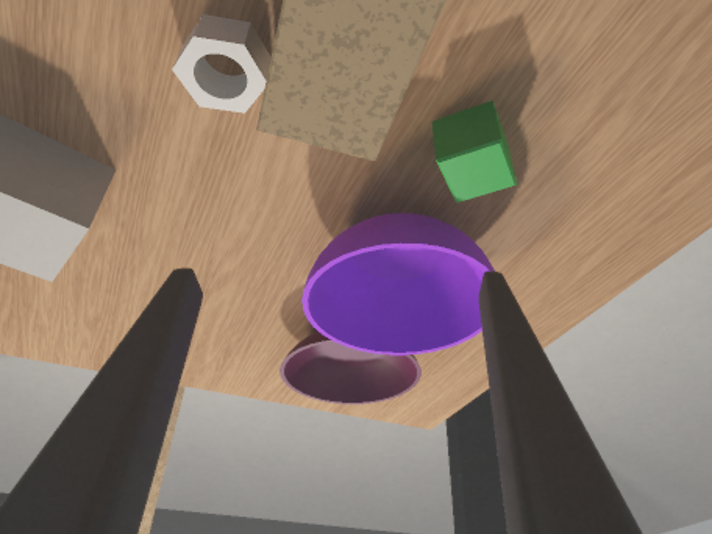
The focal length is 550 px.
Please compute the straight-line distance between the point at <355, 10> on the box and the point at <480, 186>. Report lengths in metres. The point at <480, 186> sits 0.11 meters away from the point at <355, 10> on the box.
Straight line: 0.11 m.
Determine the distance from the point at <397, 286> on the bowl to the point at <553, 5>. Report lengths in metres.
Straight line: 0.183 m.
